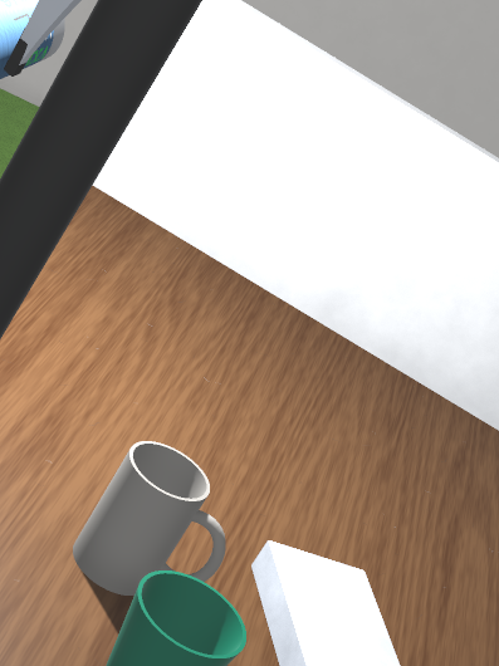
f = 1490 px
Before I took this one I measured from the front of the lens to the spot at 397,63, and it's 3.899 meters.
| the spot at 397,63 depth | 3.899 meters |
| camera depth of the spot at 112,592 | 1.125 meters |
